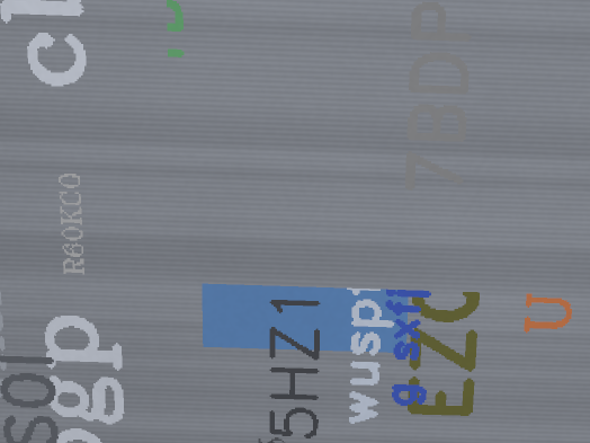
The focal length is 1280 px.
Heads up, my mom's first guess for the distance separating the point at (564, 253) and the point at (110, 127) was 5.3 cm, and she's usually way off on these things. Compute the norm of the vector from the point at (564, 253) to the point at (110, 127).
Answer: 5.1 cm.
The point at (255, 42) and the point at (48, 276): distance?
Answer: 3.6 cm.
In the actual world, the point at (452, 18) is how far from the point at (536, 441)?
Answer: 5.1 cm.
